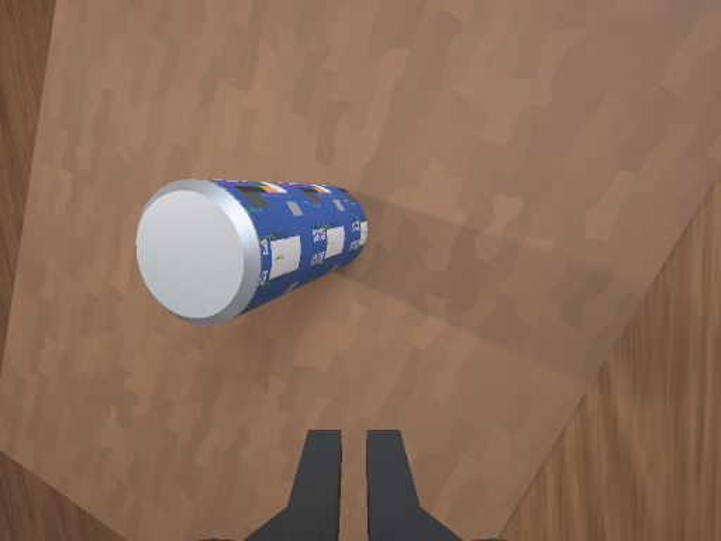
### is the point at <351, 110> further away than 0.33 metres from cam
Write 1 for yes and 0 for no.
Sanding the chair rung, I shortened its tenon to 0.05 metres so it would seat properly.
0

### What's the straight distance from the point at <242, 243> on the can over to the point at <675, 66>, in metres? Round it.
approximately 0.22 metres

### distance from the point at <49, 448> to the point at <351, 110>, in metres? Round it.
approximately 0.41 metres

